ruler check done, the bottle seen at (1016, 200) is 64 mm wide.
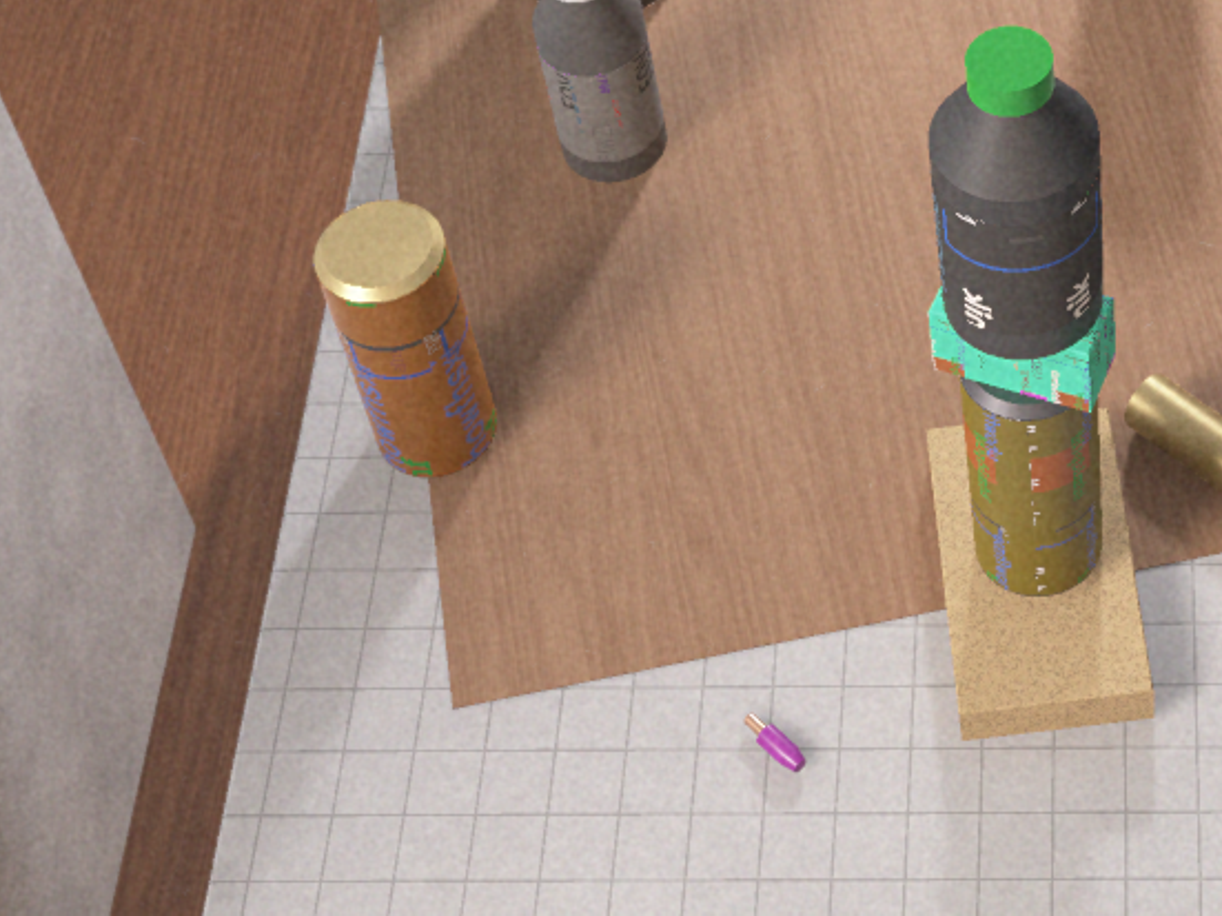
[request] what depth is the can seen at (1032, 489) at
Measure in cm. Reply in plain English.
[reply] The z-distance from the camera to the can seen at (1032, 489) is 130.2 cm.
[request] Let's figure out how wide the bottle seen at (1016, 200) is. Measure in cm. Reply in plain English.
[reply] The width across the bottle seen at (1016, 200) works out to 6.4 cm.
